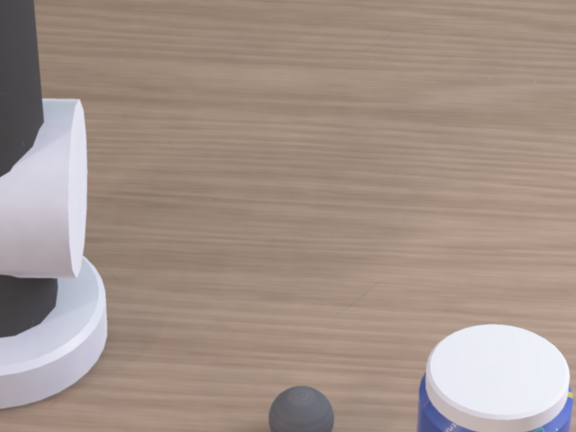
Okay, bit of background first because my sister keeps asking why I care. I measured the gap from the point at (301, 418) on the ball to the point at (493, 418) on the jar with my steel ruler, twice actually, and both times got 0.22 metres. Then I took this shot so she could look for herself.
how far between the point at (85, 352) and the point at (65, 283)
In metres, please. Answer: 0.08m
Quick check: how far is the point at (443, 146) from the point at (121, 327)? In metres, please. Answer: It comes to 0.41m.
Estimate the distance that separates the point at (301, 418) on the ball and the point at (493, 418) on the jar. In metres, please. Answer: 0.22m
